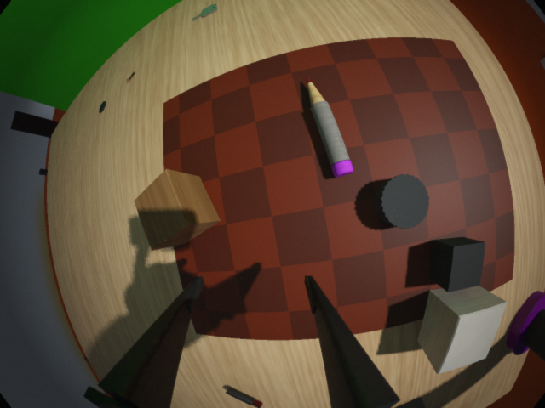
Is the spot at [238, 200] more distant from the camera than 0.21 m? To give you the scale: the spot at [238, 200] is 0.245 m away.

Yes.

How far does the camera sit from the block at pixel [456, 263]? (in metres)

0.136

